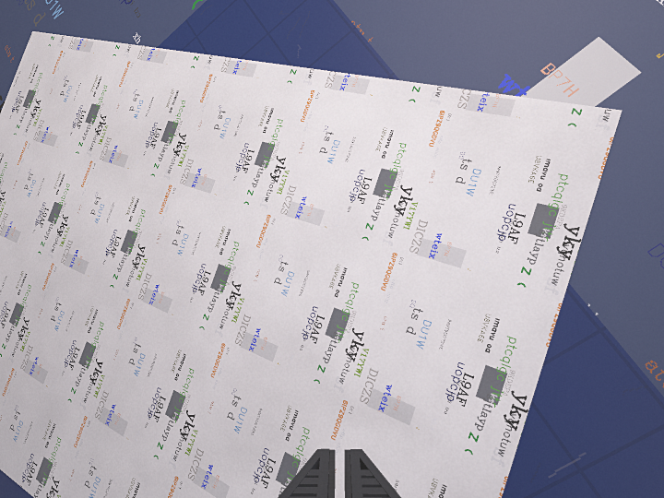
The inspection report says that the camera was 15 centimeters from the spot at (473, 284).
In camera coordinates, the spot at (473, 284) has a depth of 15 centimeters.
